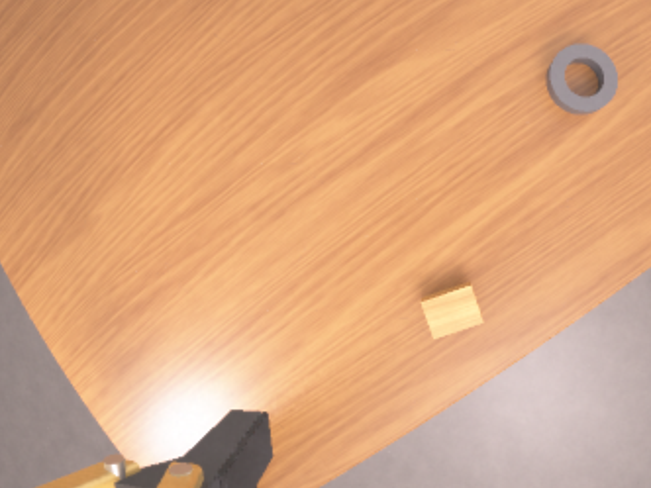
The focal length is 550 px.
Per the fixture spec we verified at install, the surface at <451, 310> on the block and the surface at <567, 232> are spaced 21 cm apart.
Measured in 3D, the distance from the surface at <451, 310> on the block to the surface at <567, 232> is 21 cm.
